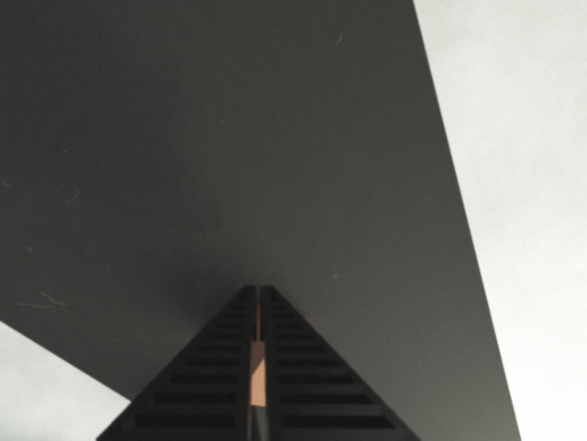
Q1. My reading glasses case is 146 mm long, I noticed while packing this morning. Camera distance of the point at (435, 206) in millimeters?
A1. 170

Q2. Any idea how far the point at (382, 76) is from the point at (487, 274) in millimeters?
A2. 138

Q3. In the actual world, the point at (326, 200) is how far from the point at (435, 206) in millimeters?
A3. 56

